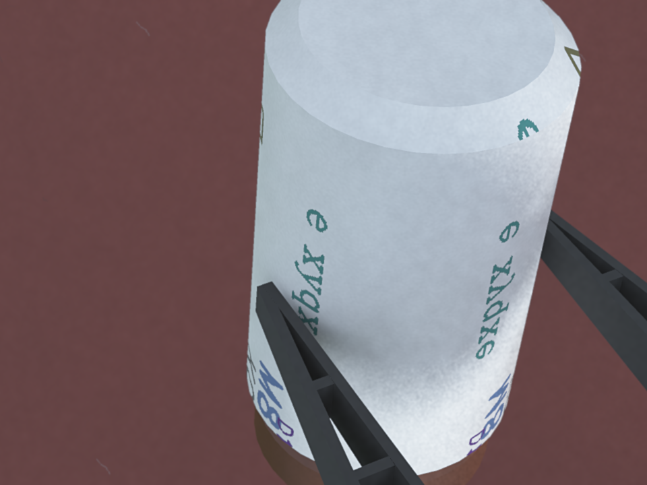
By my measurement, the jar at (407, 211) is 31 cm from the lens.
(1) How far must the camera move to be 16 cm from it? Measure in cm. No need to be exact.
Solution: 15 cm
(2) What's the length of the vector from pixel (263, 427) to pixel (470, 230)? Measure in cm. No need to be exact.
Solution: 9 cm
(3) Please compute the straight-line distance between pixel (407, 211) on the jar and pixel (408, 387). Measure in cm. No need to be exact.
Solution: 5 cm
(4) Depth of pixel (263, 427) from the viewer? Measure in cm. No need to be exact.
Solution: 39 cm
